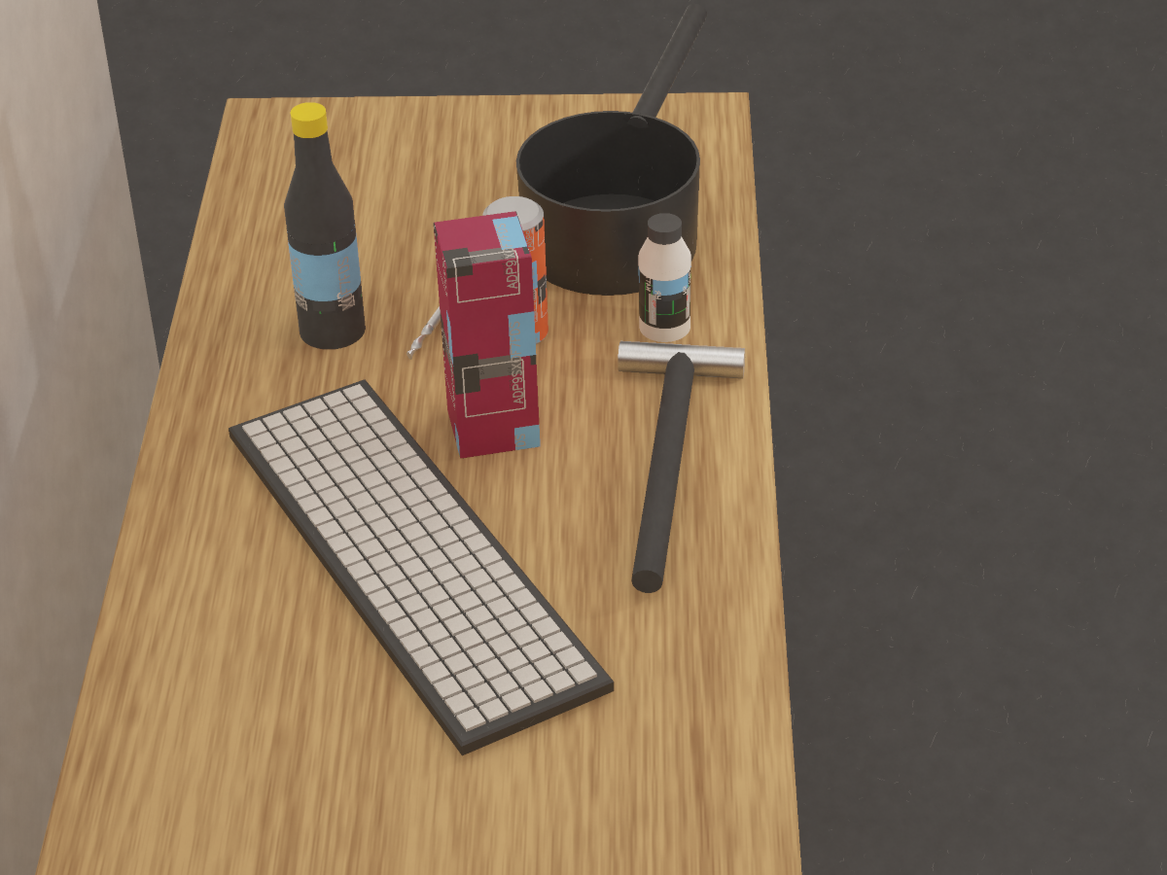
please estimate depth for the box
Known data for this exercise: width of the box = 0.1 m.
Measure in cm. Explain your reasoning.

Real size ≈ 10.0 cm (as stated)
Opposite edges: (442, 338), (534, 331)
Size in the image = √((534 - 442)² + (338 - 331)²) = 92 px
Focal length ≈ 2420 px
Depth = focal length × real size / size in the image = 2420 × 10.0 / 92 = 263.0 cm
